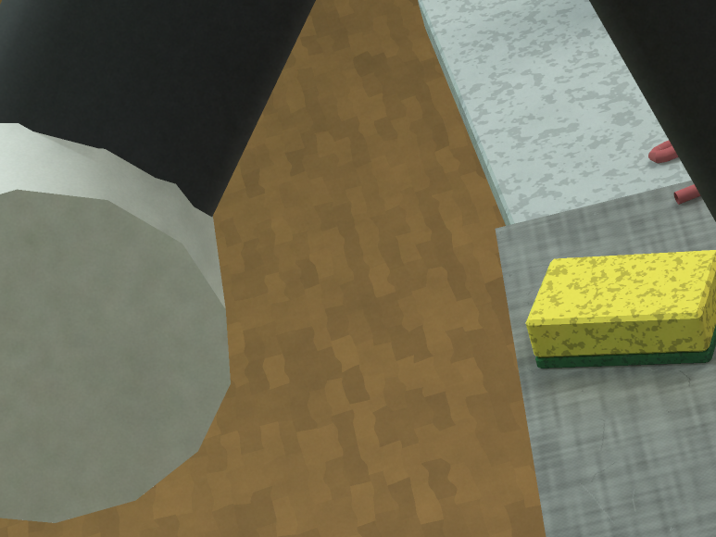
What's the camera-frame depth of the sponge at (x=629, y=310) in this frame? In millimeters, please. Somewhere near 1091 millimeters.
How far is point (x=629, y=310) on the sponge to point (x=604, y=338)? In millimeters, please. It's about 18 millimeters.
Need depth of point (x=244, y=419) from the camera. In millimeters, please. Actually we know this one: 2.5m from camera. The stated value is 2500 millimeters.
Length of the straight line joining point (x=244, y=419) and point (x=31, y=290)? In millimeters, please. It comes to 1904 millimeters.
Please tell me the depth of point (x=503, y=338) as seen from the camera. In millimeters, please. 2501 millimeters.
